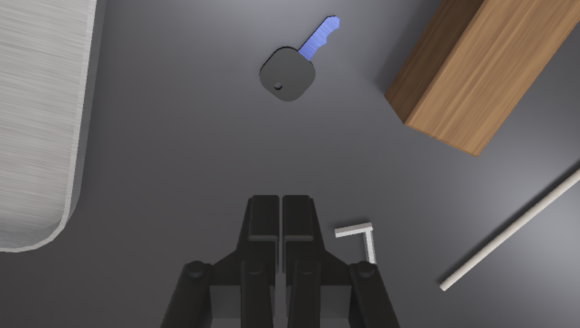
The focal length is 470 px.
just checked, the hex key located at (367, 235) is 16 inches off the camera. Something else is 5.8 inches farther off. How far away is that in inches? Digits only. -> 21.8
